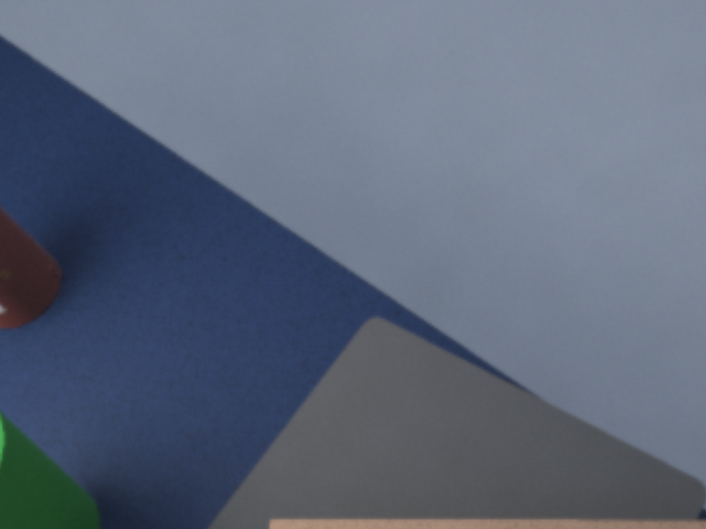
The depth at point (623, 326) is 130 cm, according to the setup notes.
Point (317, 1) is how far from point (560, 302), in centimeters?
roughly 97.8 cm

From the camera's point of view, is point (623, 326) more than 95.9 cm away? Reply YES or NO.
YES

